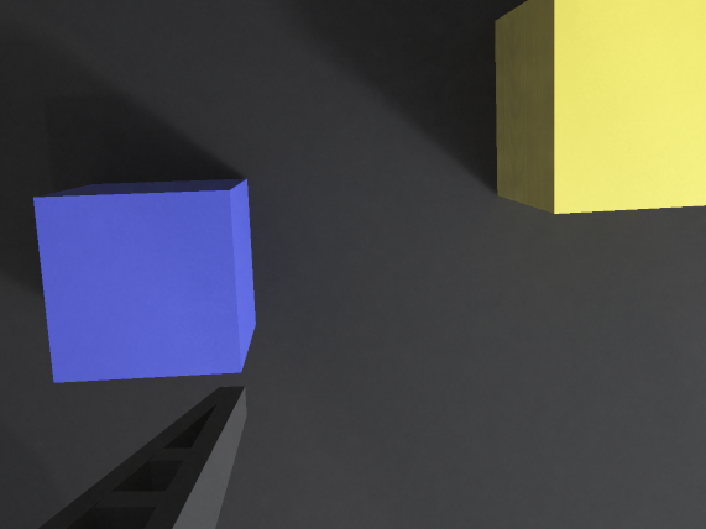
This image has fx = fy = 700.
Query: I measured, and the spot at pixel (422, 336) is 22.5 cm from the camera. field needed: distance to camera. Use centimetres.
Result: The z-distance from the camera to the spot at pixel (422, 336) is 22.5 cm.
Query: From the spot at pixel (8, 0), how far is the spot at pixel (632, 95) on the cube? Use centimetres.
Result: The spot at pixel (632, 95) on the cube and the spot at pixel (8, 0) are 17.2 cm apart.
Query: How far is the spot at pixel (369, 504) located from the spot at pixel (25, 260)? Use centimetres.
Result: From the spot at pixel (369, 504) to the spot at pixel (25, 260) it is 13.4 cm.
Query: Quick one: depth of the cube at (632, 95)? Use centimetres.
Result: The camera is separated from the cube at (632, 95) by 16.2 cm.
